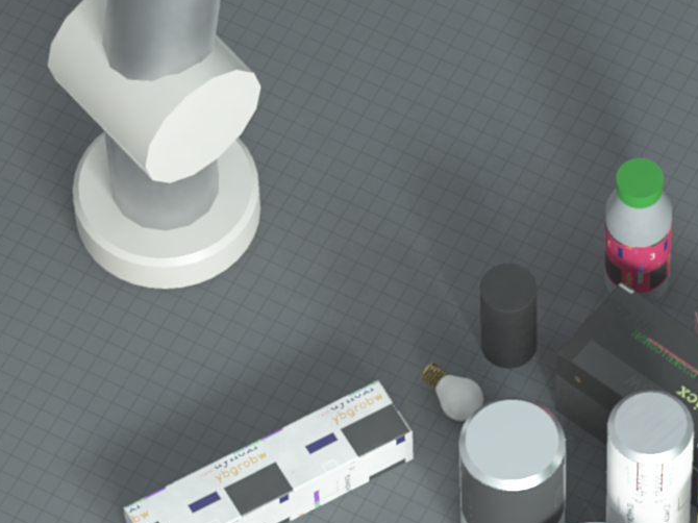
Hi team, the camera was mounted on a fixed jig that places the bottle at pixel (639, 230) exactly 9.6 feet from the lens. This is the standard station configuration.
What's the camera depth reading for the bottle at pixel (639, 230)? The depth is 9.6 feet.
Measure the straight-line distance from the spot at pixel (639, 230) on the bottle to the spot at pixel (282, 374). It comes to 0.7 feet.
